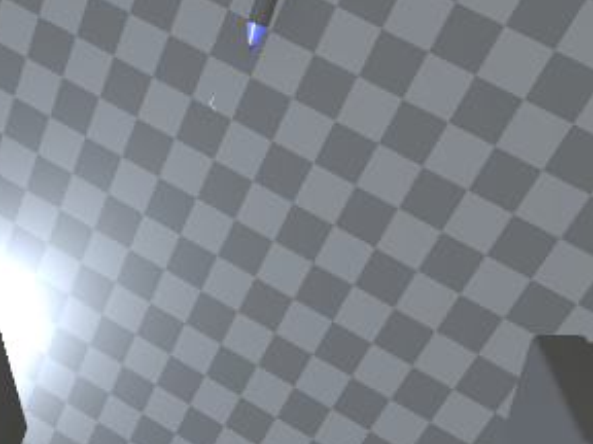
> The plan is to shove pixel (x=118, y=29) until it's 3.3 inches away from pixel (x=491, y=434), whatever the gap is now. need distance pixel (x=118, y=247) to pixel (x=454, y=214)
6.5 inches.
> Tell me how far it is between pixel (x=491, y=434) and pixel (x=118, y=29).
10.1 inches.
